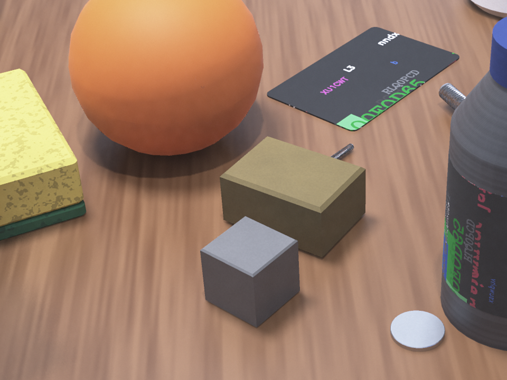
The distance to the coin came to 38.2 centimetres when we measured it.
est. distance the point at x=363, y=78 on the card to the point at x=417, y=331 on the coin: 17.8 centimetres
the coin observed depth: 38.2 centimetres
